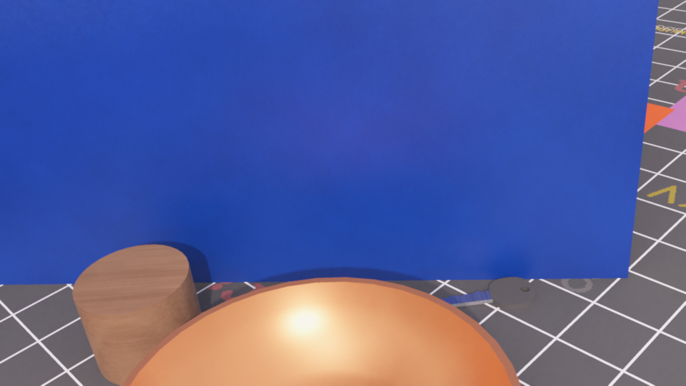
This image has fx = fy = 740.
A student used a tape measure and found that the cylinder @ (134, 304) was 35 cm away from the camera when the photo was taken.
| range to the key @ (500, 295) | 39 cm |
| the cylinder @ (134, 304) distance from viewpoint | 35 cm |
